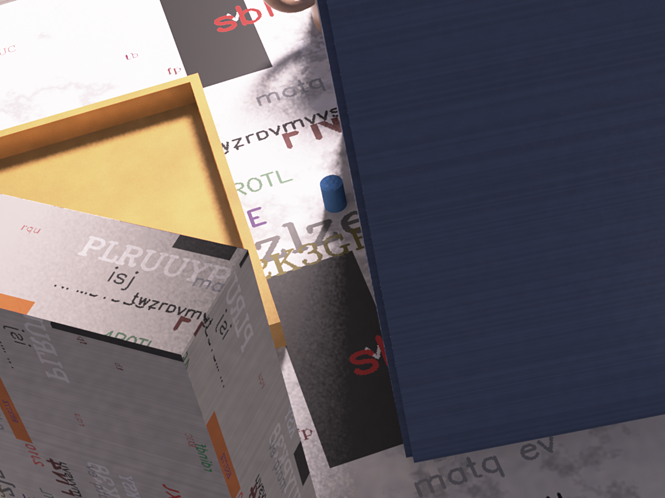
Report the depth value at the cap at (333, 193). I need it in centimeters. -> about 91.7 cm
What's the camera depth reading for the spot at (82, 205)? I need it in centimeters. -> about 96.2 cm
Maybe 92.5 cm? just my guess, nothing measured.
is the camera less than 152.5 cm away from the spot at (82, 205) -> yep
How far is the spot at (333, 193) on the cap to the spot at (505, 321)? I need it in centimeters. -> about 22 cm
